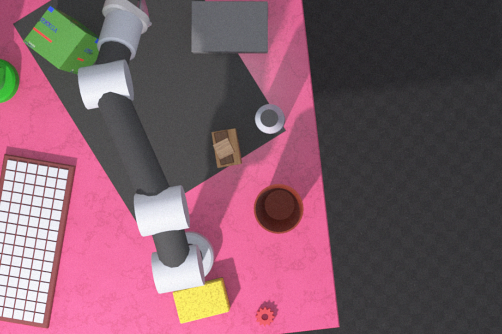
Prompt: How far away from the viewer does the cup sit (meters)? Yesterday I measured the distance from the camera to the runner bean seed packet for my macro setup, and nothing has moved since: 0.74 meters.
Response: I'd estimate 1.86 meters.

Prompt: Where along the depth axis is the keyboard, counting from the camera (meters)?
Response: I'd estimate 1.84 meters.

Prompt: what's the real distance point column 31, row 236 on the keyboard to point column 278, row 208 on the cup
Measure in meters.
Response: About 0.45 meters, straight-line.

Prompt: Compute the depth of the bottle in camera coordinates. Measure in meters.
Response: Close to 1.7 meters.

